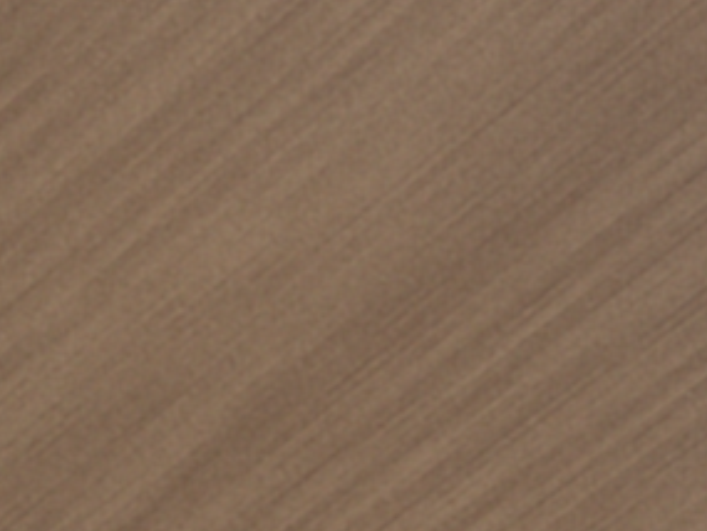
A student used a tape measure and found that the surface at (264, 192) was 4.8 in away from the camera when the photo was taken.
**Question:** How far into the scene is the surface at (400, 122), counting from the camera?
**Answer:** 4.8 in

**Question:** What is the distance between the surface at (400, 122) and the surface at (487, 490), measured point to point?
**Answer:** 1.4 in

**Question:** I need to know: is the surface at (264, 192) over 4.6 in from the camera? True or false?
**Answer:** true

